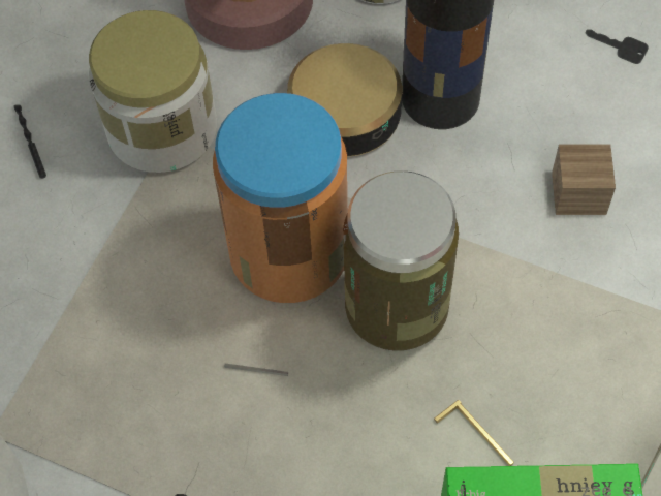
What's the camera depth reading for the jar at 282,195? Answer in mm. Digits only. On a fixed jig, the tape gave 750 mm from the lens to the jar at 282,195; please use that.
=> 750
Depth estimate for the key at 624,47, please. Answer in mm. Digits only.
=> 973
